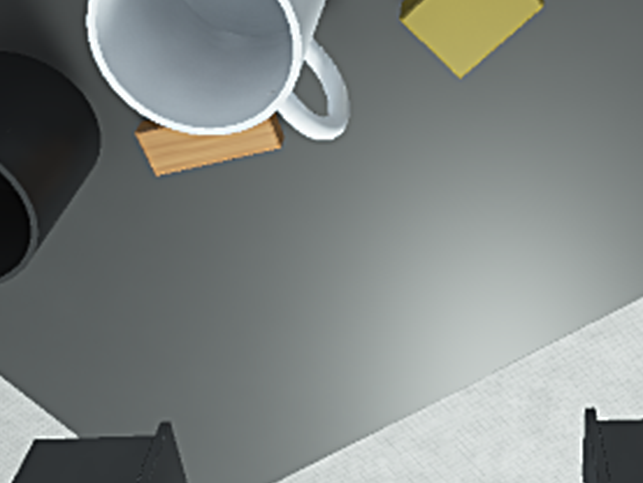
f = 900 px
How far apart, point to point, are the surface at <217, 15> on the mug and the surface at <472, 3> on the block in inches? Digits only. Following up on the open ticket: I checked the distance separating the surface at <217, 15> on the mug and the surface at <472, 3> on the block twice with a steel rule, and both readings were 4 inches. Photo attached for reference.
4
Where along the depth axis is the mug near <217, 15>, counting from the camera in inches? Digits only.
14
